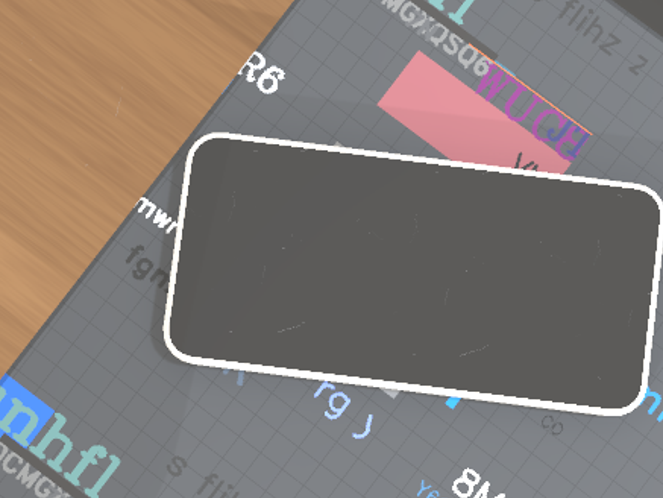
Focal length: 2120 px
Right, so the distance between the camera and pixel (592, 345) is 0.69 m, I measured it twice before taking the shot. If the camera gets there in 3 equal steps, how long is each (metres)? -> 0.23
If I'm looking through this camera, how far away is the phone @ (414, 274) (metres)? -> 0.695
